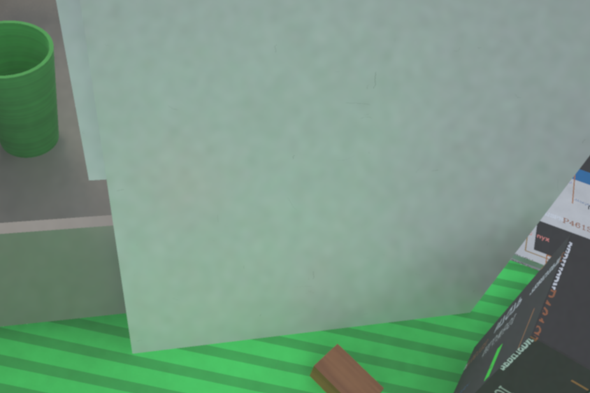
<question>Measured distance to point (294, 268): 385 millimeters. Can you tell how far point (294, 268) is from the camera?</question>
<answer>385 millimeters.</answer>
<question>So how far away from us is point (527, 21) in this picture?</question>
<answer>Roughly 261 millimeters.</answer>
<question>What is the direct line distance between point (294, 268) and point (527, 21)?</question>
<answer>Roughly 199 millimeters.</answer>
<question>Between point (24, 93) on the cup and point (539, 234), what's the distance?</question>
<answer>Roughly 441 millimeters.</answer>
